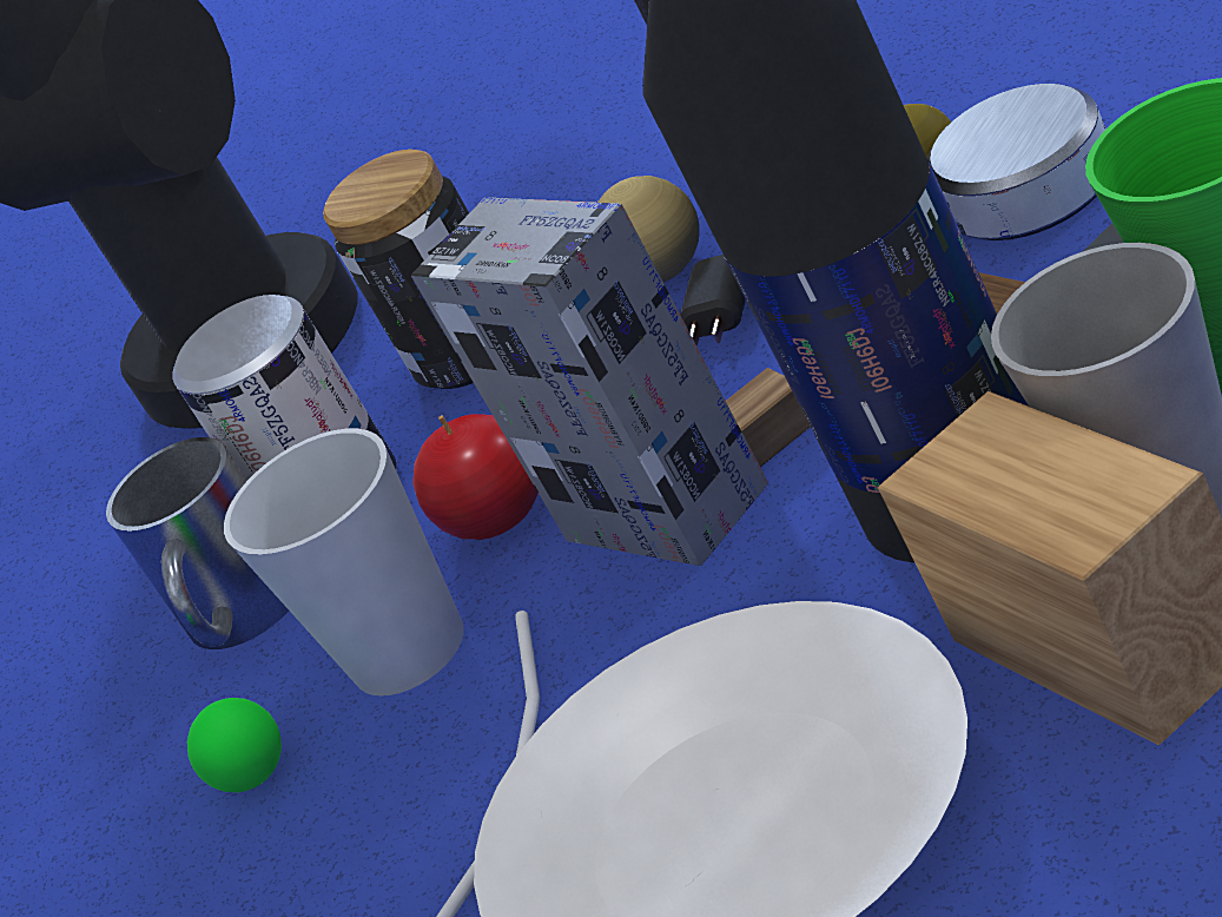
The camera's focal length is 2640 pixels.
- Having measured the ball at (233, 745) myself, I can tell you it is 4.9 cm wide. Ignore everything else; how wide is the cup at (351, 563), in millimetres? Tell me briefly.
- 84 mm wide.
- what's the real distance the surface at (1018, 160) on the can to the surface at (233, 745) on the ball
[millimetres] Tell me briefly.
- 535 mm
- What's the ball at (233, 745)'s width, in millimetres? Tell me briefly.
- Based on your figure, 49 mm.
